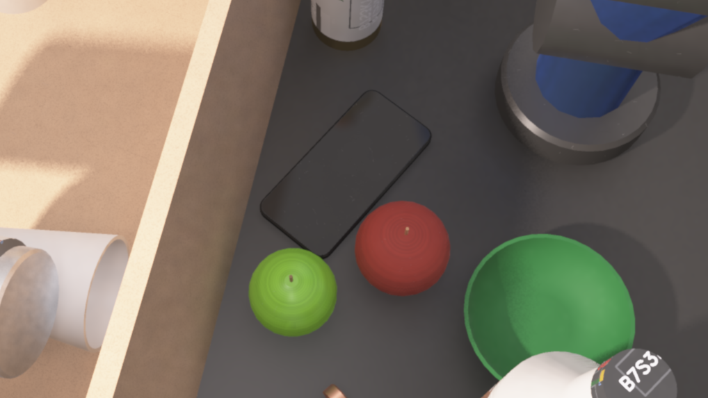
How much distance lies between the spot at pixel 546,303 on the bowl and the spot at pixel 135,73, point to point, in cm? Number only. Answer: 39.6
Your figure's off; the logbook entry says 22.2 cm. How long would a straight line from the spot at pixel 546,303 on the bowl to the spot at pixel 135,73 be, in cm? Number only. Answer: 22.2
